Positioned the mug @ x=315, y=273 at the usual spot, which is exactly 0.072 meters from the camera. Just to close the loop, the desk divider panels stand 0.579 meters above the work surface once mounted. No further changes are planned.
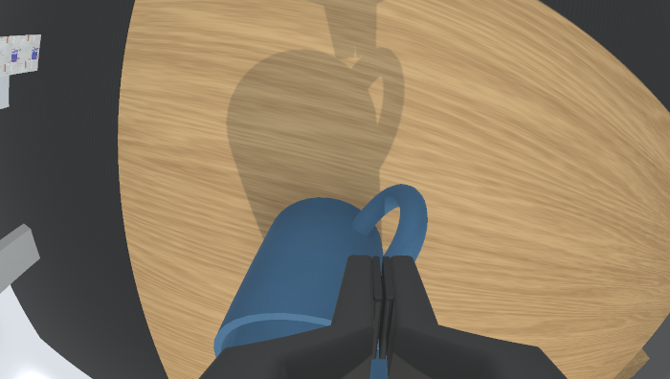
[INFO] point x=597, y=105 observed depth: 0.09 meters
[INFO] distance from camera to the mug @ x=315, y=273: 0.072 meters
